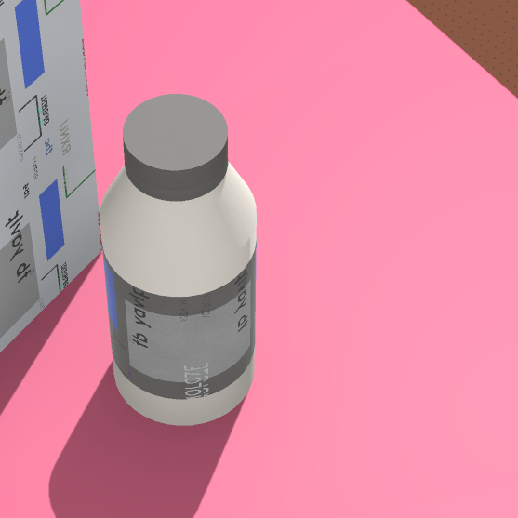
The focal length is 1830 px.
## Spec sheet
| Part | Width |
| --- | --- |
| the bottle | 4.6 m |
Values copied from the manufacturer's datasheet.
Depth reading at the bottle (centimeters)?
53.5 cm.
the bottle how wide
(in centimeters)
That 4.6 m doesn't fit this picture. I'd estimate 4.6 cm.
